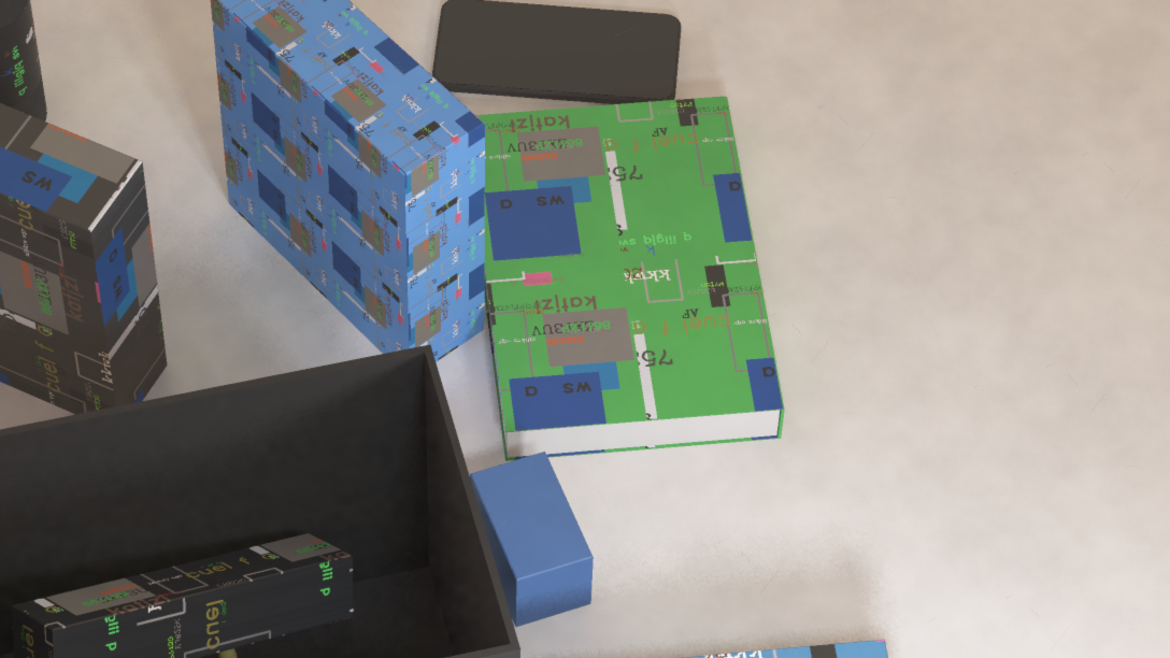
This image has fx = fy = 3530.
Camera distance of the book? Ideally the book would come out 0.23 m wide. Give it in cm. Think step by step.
True size ≈ 17.0 cm
Edge pixels: (484, 288), (757, 266)
Apparent size = √((757 − 484)² + (288 − 266)²) = 274 px
Depth = focal length × true size ÷ apparent size = 3530 × 17.0 ÷ 274 = 219.0 cm
